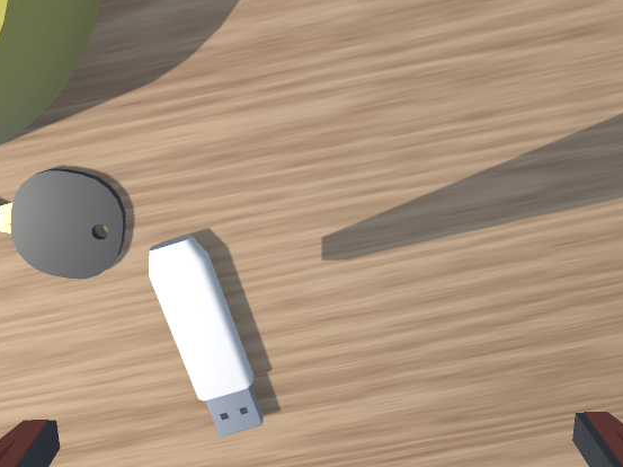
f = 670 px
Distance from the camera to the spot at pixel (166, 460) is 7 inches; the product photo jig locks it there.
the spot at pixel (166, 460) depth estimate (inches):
7
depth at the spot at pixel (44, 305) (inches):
7
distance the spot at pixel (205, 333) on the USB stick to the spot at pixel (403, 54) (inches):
3
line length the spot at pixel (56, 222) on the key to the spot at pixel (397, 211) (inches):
3
